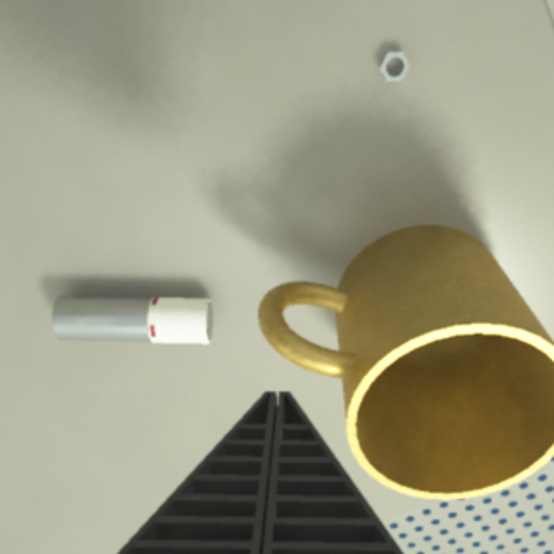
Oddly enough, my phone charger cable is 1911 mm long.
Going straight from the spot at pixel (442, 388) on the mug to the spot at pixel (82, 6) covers 218 mm.
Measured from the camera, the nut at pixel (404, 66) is 214 mm away.
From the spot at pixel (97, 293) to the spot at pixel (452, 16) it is 190 mm.
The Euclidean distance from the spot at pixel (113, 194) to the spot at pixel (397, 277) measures 126 mm.
